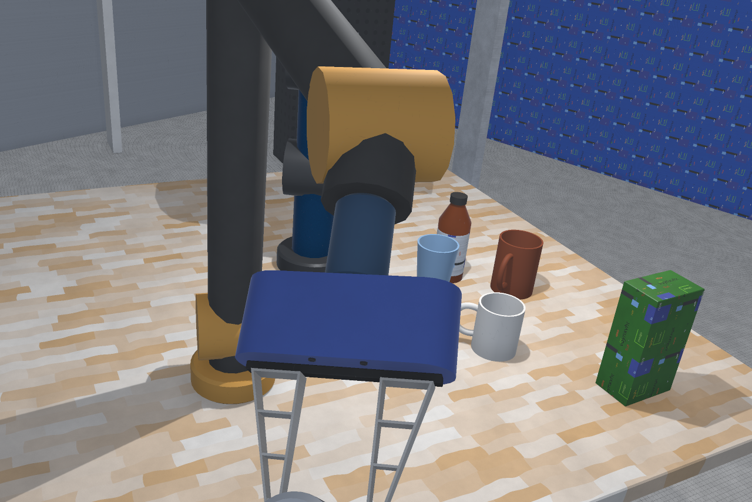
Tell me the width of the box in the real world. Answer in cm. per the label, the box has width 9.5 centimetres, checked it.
9.5 centimetres
